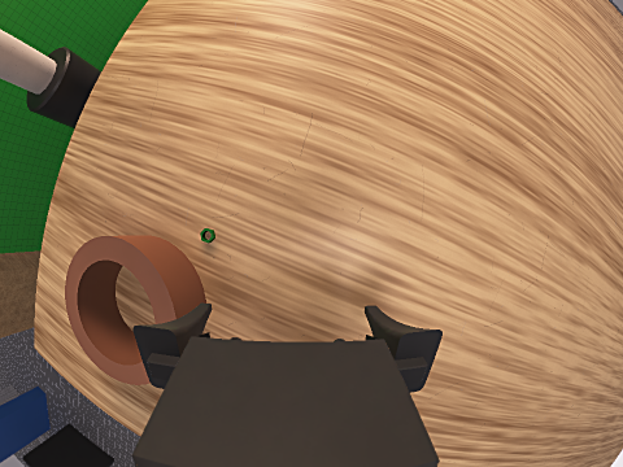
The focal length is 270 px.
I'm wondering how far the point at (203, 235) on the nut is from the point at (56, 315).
21.5 centimeters
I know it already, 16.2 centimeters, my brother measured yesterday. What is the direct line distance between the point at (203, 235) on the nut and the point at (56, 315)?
16.2 centimeters
